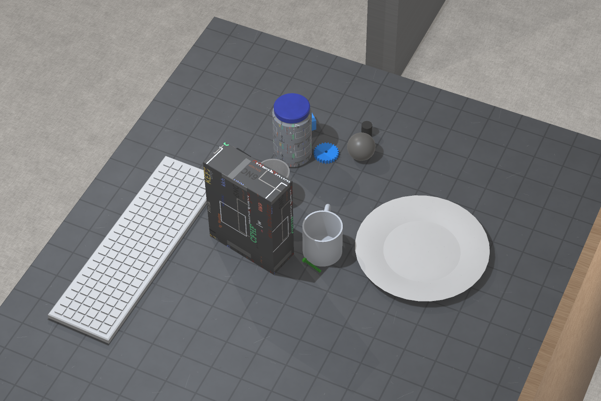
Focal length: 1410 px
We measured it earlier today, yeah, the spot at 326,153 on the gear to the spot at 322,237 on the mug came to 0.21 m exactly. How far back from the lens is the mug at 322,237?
2.66 m.

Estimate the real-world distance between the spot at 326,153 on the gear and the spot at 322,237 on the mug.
0.21 m.

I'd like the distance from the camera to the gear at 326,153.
2.79 m.

